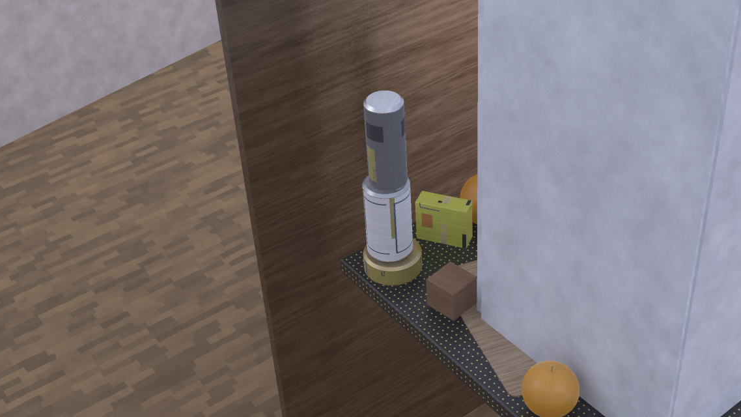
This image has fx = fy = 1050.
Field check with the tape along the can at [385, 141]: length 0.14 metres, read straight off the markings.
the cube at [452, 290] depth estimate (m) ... 1.42
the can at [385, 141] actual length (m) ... 0.14
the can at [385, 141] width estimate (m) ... 0.05
